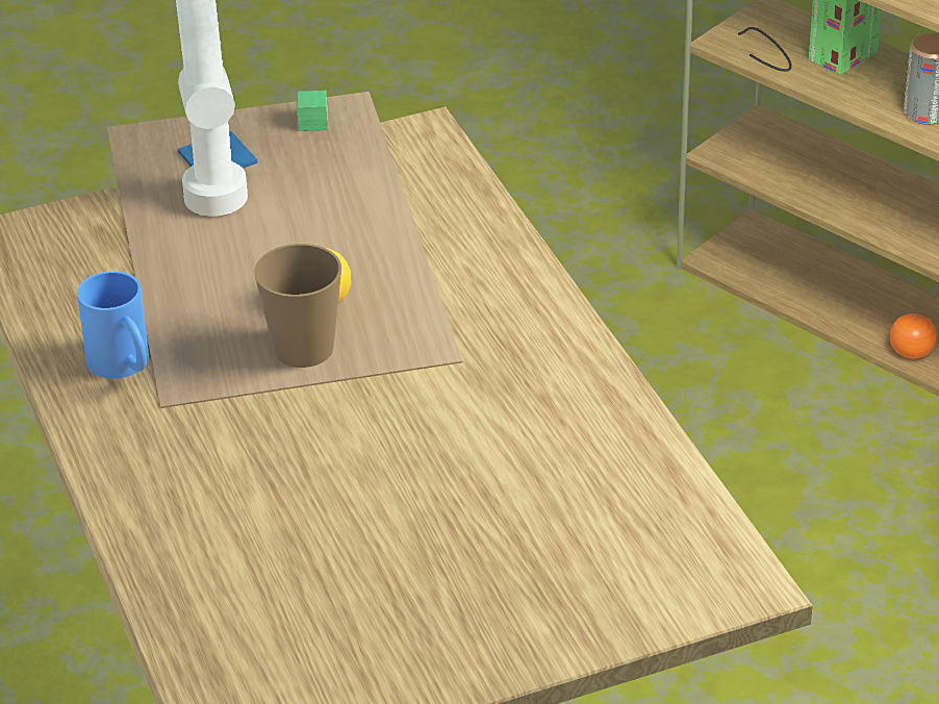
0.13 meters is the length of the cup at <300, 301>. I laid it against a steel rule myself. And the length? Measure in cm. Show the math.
True size: about 13.0 cm (your figure)
So the length is 13.0 cm.
